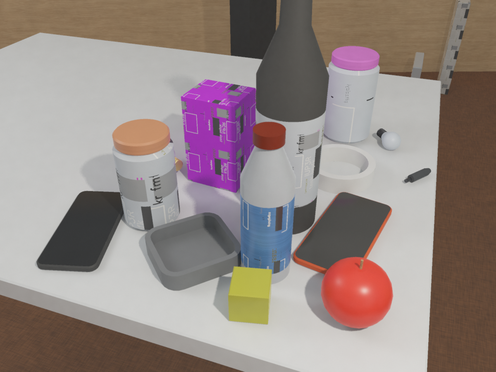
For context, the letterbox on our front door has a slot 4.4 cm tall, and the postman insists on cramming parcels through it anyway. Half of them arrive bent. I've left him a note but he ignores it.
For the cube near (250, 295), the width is 3.9 cm.
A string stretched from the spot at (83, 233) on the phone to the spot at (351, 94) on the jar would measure 41.9 cm.
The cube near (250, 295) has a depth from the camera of 43.9 cm.
